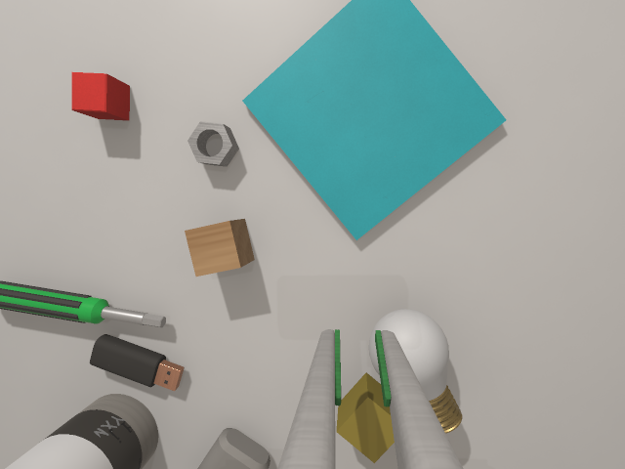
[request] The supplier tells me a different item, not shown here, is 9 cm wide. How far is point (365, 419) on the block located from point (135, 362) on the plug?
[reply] Around 12 cm.
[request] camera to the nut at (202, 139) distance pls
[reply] Around 17 cm.
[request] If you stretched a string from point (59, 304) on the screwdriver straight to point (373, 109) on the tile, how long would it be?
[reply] Around 18 cm.
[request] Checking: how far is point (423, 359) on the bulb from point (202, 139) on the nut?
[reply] Around 14 cm.
